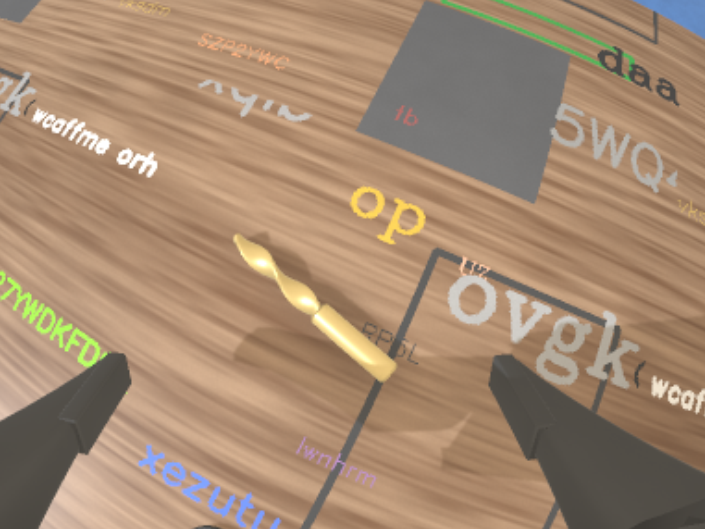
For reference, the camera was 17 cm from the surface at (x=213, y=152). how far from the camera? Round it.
17 cm

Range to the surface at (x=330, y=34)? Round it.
approximately 19 cm

